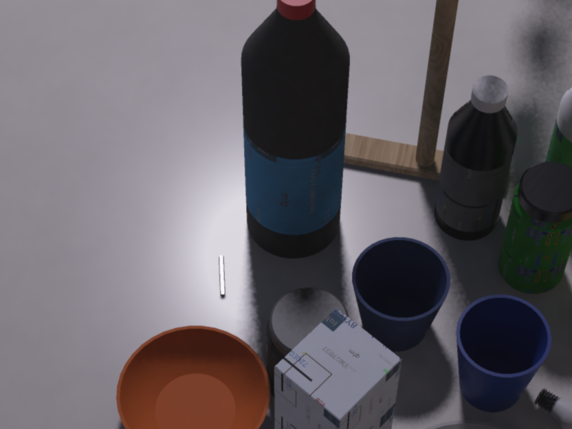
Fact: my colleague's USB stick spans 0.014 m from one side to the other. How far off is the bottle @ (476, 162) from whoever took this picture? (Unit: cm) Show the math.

True size: about 5.9 cm
Opposite edges: (444, 152), (511, 163)
Apparent size = sqrt((511 - 444)^2 + (163 - 152)^2) = 68 px
Focal length: about 1460 px
Depth = focal length * true size / apparent size = 1460 * 5.9 / 68 = 126.7 cm
